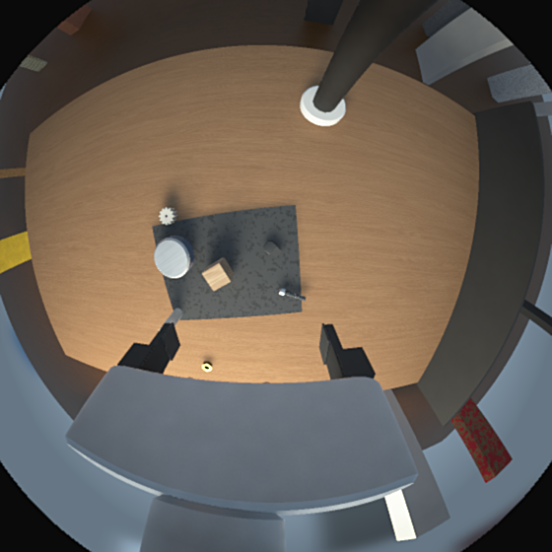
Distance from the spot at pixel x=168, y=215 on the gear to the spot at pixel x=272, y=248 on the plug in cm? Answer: 22.3 cm
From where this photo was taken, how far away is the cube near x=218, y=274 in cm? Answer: 38.3 cm
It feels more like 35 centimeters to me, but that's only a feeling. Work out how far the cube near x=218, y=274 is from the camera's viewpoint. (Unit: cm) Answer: 38.3 cm
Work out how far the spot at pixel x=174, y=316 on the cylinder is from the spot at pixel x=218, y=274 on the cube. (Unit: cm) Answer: 15.8 cm
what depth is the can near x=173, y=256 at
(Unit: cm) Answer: 37.6 cm
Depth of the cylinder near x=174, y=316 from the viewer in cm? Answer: 42.4 cm
